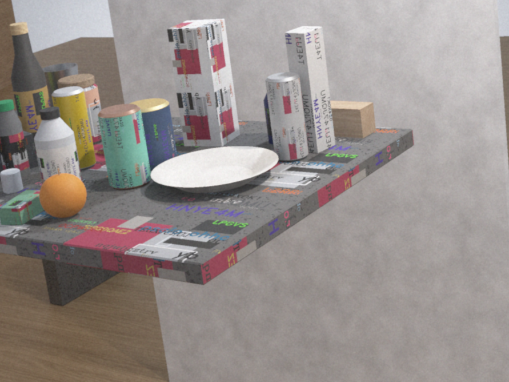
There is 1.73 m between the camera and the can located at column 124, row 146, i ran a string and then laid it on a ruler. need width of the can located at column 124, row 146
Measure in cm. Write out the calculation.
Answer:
Distance from the camera = 173.0 cm (your figure)
Edge pixels: (104, 150), (145, 143)
Span in the image = √((145 - 104)² + (150 - 143)²) = 42 px
Focal length ≈ 1130 px
Real span = distance from the camera · span in the image / focal length = 173.0 · 42 / 1130 = 6.4 cm
